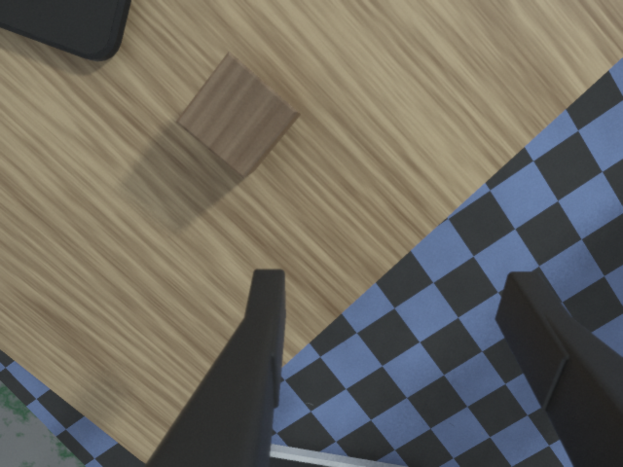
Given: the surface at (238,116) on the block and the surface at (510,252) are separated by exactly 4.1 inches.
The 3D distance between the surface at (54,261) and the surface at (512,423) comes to 7.2 inches.
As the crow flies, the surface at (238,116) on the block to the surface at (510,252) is 4.1 inches.
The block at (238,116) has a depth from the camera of 4.8 inches.
